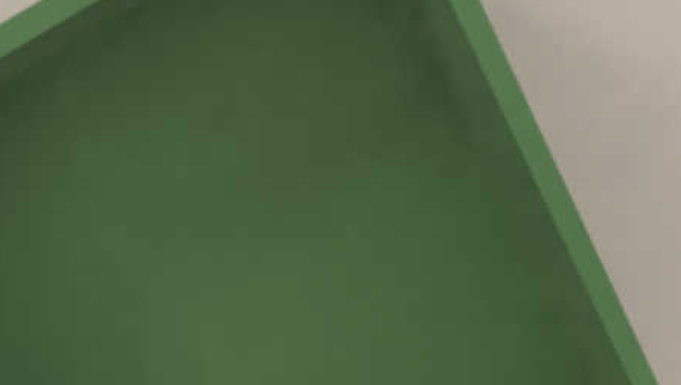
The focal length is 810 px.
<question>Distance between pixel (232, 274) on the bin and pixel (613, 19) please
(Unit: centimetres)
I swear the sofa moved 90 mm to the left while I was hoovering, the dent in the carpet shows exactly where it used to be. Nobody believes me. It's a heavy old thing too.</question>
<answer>12.7 cm</answer>
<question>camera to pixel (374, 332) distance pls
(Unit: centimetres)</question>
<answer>23.9 cm</answer>
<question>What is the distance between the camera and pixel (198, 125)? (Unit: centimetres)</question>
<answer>22.3 cm</answer>
